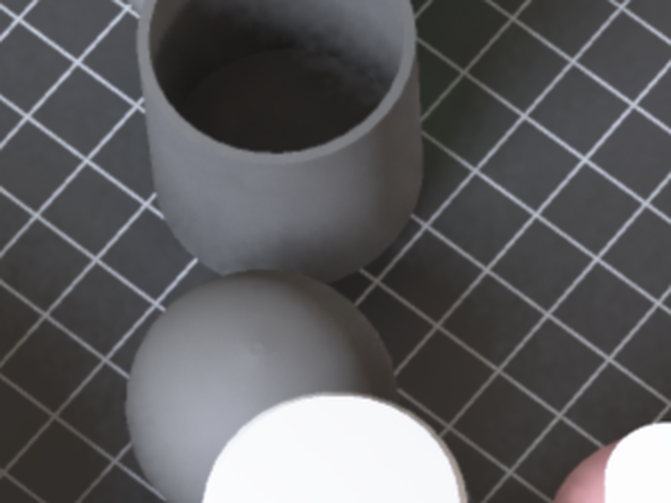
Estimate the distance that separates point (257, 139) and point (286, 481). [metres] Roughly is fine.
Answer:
Approximately 0.2 m.
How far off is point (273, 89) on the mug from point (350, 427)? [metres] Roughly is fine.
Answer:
Looks like 0.2 m.
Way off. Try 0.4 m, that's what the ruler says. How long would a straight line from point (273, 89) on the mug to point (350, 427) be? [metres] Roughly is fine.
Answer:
You said it's 0.4 m.
